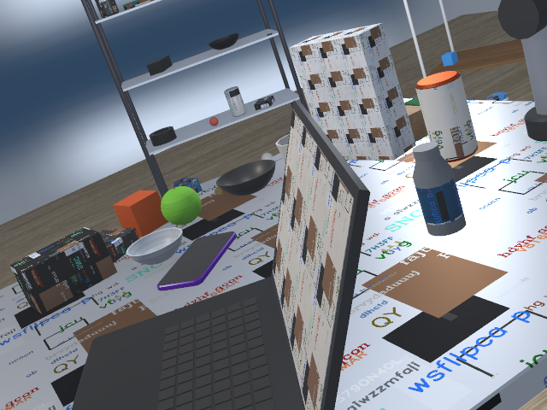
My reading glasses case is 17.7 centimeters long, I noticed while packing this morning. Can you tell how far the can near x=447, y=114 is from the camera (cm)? 102.1
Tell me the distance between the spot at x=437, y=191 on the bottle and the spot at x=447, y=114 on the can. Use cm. 24.1
